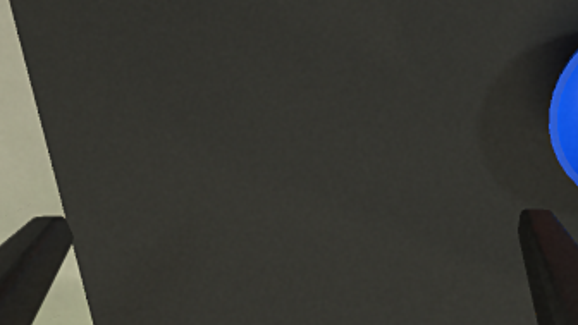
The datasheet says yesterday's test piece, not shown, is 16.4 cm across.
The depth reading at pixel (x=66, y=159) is 33.7 cm.
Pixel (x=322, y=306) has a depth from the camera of 33.2 cm.
